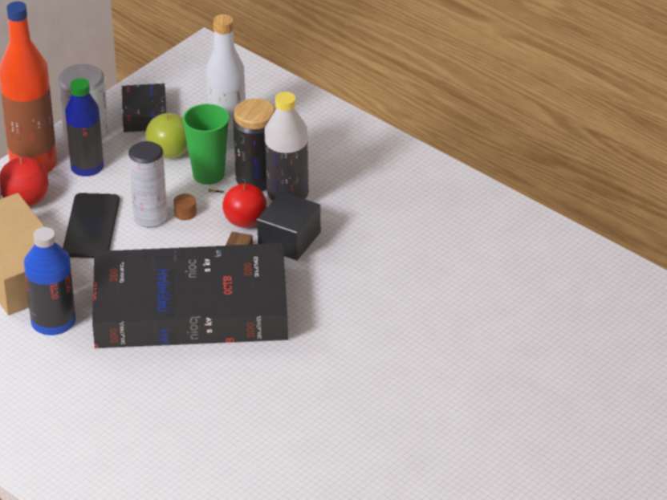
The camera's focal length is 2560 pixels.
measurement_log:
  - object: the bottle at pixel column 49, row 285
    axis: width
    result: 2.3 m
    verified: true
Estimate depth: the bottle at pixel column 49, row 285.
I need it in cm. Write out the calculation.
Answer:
2.3 m can't be right, so I'll go by the picture.
Physical size ≈ 6.7 cm
Edges: (25, 283), (72, 278)
Size in the image = √((72 − 25)² + (283 − 278)²) = 47 px
Depth = focal length × physical size / size in the image = 2560 × 6.7 / 47 = 364.9 cm
